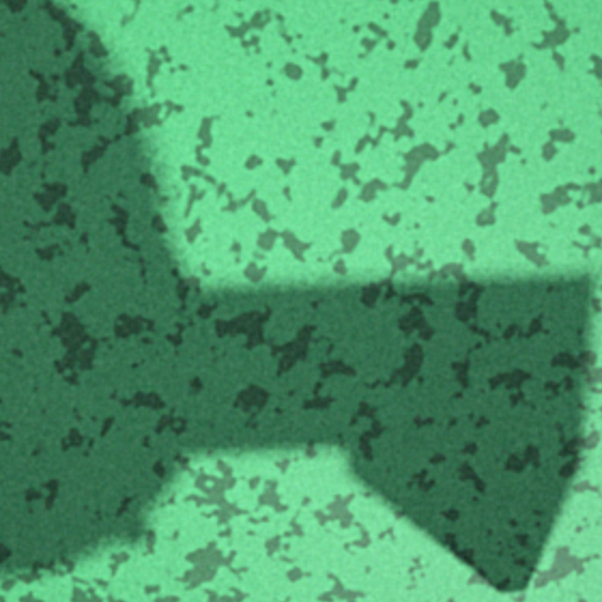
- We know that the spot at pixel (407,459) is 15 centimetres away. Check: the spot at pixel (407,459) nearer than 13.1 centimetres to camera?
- No.
